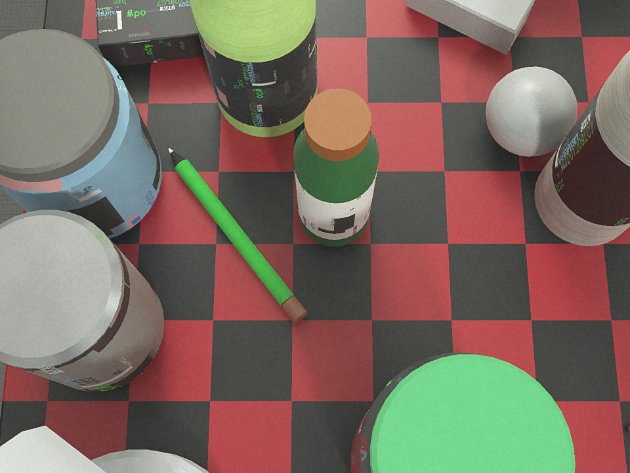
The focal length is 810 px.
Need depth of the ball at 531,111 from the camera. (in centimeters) about 45.2 centimeters
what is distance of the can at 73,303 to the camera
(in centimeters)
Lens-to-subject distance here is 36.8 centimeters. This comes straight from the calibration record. 36.8 centimeters
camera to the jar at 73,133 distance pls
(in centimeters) about 39 centimeters
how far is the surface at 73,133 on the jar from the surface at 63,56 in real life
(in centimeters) about 4.2 centimeters
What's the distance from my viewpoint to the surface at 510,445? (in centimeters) about 30.6 centimeters
